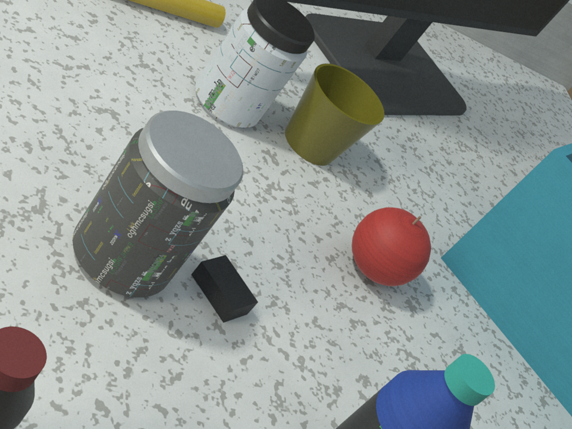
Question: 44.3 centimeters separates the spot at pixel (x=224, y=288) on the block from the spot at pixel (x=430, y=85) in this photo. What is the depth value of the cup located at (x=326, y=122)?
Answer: 65.9 centimeters

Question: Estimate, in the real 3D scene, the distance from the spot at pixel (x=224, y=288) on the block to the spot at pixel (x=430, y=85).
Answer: 44.3 centimeters

